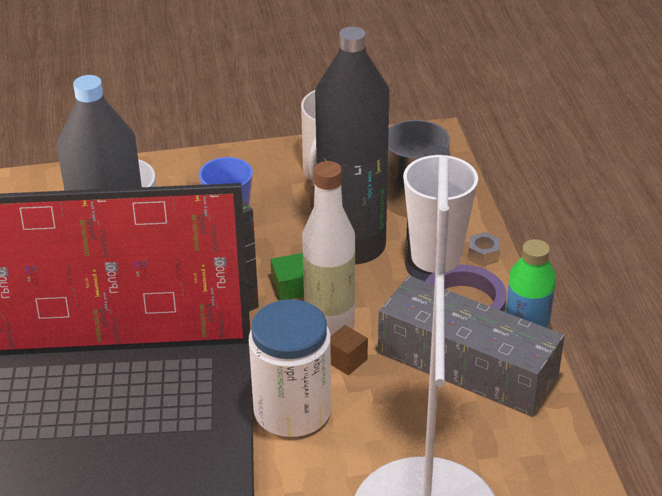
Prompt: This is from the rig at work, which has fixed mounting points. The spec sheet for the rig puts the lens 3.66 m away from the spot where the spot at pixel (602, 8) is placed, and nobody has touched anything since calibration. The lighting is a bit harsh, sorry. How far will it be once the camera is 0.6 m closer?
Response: 3.06 m

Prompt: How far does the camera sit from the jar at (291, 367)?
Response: 1.37 m

